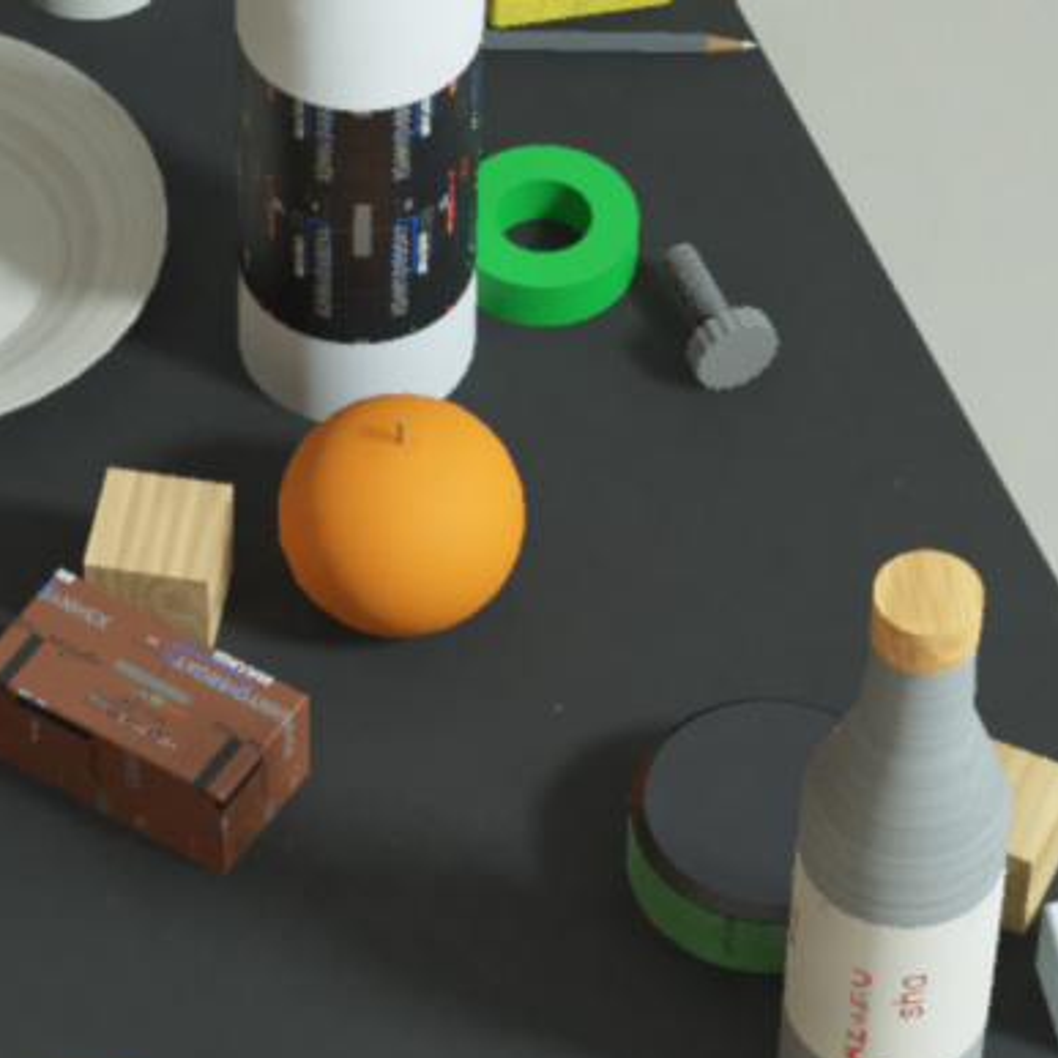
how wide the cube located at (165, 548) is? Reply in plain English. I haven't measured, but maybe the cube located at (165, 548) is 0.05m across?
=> 0.04m
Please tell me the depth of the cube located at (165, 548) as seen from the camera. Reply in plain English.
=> The cube located at (165, 548) sits about 2.32m away.
